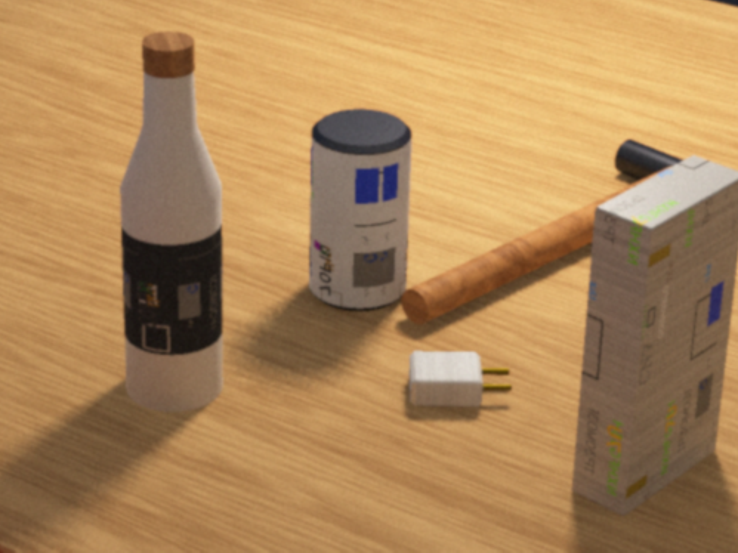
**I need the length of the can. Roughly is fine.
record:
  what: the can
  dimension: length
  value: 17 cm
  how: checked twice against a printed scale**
17 cm.

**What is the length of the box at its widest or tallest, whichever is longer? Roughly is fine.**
25 cm.

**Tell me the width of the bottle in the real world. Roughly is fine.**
7 cm.

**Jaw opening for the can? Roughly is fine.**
8 cm.

